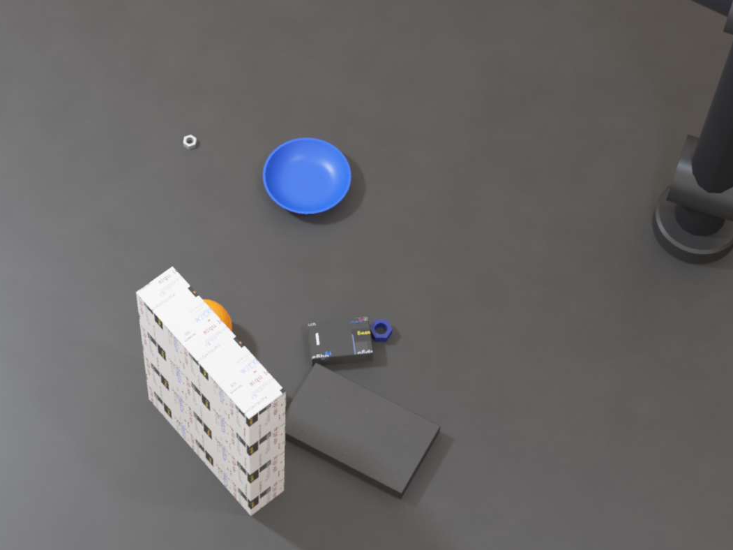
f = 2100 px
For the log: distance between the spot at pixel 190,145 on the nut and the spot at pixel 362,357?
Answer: around 1.3 ft
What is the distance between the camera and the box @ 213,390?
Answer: around 7.8 ft
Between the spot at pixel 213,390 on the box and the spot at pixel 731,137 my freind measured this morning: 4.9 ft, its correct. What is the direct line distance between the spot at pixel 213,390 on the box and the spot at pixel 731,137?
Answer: 4.9 ft
